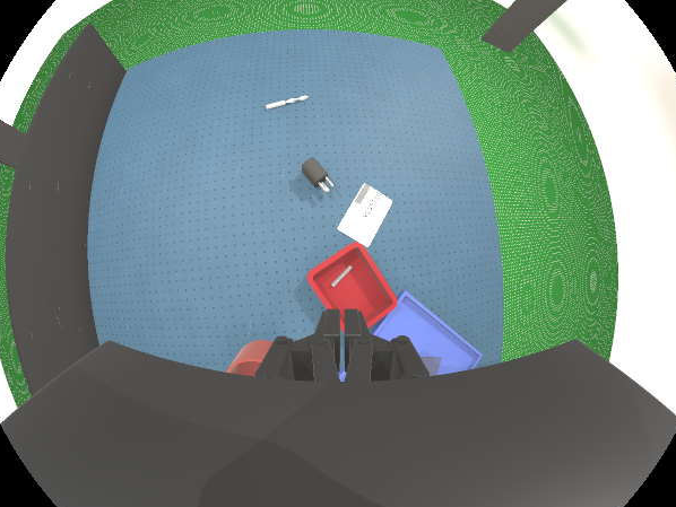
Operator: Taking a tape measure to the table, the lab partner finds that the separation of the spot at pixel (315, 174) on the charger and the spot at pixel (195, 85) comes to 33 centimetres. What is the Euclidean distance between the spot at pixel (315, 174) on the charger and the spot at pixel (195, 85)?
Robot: 33 centimetres.
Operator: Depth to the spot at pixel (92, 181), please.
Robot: 28.4 centimetres.
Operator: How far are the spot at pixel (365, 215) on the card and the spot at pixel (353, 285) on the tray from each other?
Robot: 10.6 centimetres.
